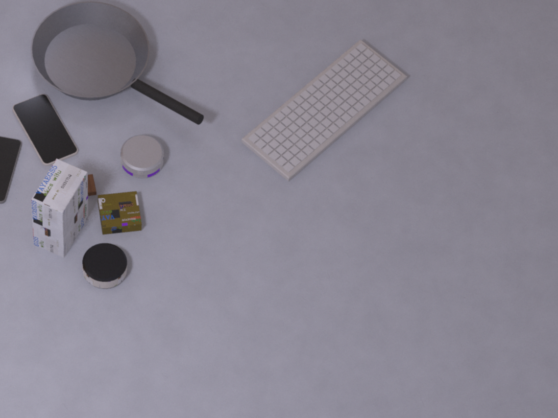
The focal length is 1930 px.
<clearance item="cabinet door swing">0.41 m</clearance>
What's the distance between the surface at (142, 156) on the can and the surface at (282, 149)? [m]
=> About 0.28 m, straight-line.
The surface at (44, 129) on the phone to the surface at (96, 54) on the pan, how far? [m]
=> The distance is about 0.21 m.
